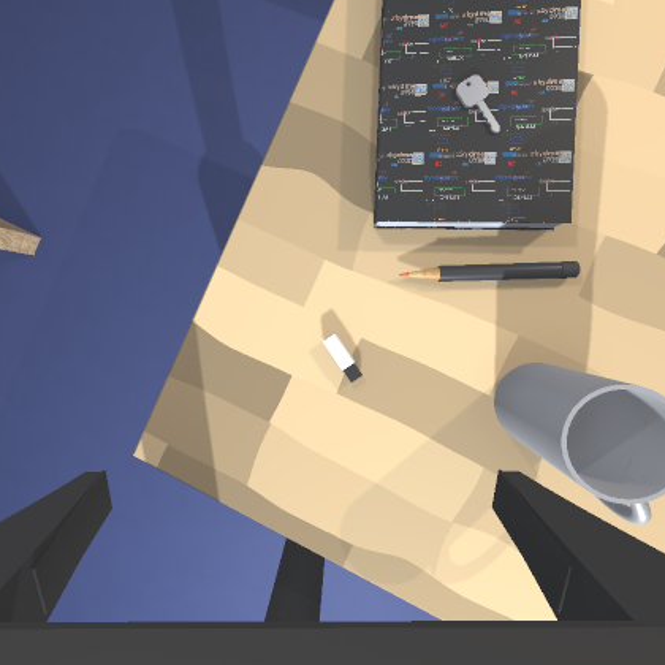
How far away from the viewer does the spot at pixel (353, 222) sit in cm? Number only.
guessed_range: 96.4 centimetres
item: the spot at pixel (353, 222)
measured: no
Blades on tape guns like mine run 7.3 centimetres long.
35

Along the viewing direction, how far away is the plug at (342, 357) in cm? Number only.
34.5

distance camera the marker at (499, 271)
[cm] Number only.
33.4

